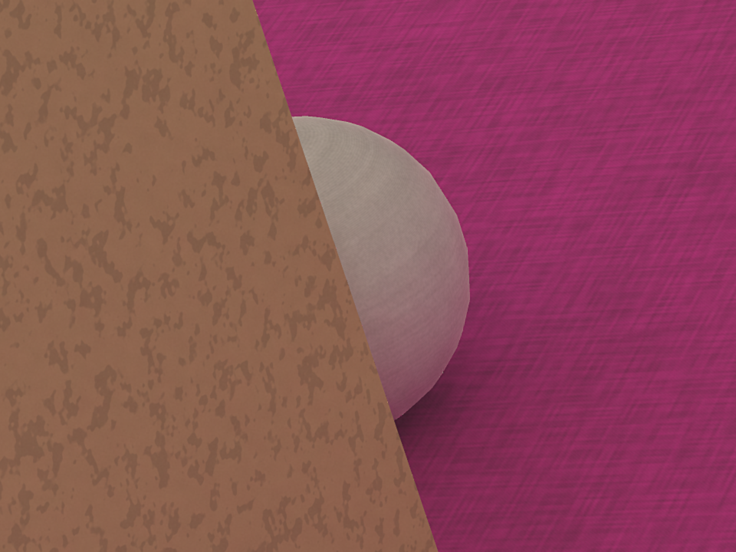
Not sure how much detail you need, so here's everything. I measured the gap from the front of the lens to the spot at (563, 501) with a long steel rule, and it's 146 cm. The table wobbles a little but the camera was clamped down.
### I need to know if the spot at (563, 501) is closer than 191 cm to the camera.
Yes

